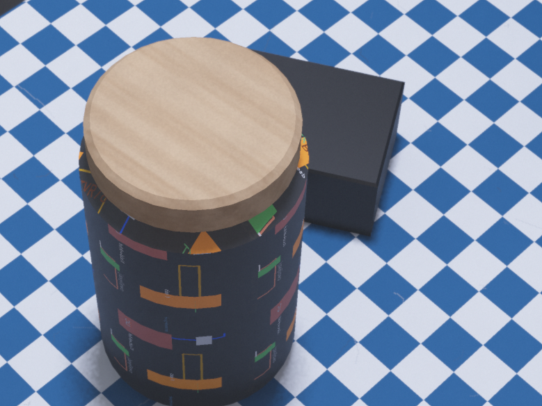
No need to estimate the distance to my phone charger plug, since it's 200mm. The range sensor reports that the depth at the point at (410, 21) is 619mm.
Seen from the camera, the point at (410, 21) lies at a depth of 619mm.
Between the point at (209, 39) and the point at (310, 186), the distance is 109mm.
